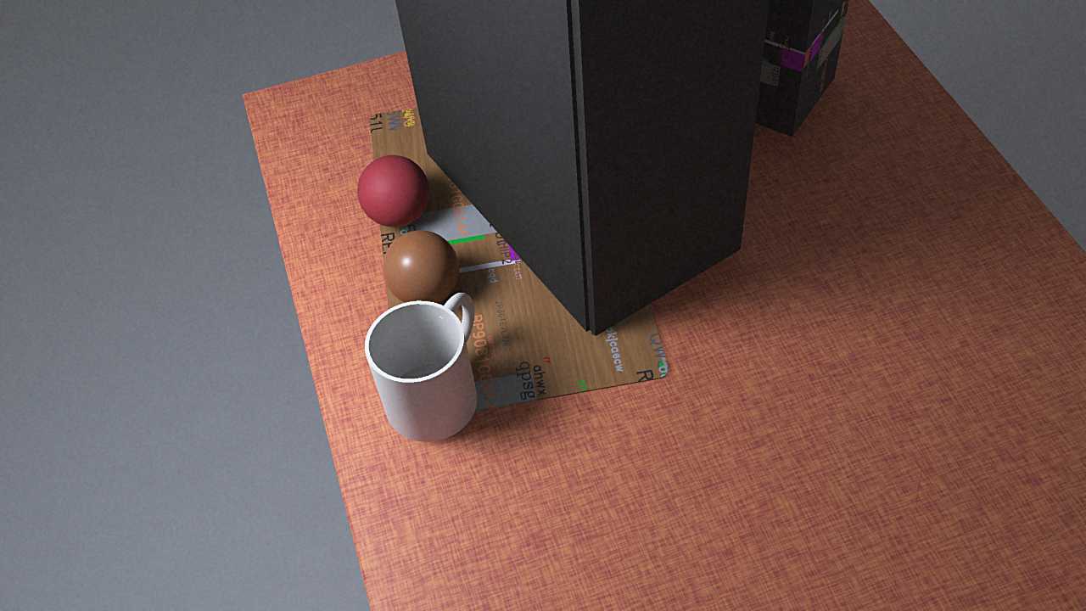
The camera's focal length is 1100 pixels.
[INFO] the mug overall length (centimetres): 11.3
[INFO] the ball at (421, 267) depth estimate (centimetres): 93.1
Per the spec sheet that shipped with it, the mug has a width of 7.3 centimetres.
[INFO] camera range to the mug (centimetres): 92.1
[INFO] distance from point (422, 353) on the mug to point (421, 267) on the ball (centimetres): 7.2
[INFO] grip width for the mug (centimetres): 7.3
